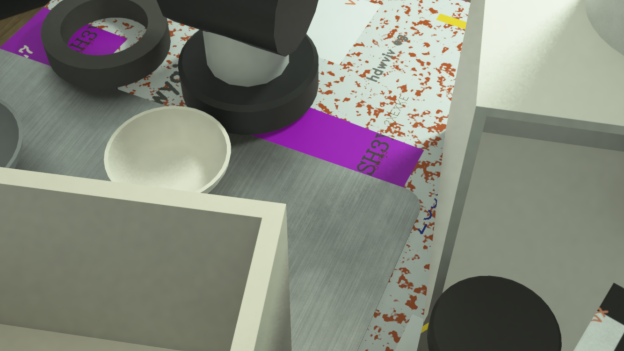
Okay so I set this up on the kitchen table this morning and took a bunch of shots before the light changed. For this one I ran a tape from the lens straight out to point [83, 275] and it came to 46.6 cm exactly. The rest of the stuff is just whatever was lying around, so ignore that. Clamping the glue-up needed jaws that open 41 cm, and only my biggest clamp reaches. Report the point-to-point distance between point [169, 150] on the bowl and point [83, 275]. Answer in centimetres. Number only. 17.8
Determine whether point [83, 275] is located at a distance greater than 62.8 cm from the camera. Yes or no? no
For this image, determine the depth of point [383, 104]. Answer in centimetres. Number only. 66.3
